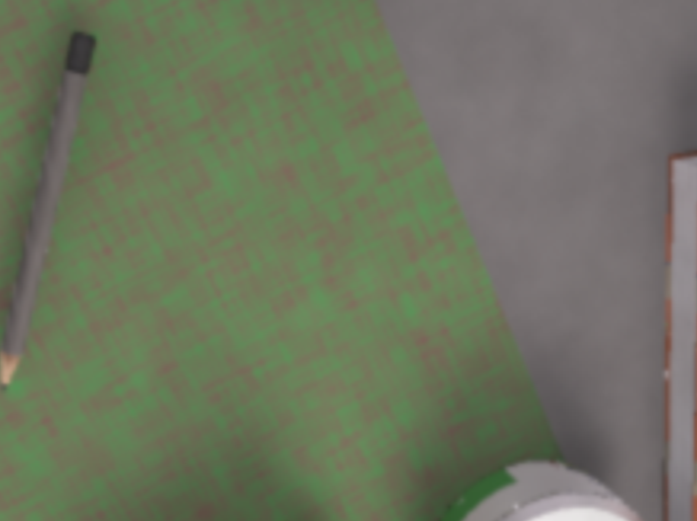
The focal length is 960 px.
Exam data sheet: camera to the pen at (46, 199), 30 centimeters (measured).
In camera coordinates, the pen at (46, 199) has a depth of 30 centimeters.
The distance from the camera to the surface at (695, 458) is 38.6 centimeters.
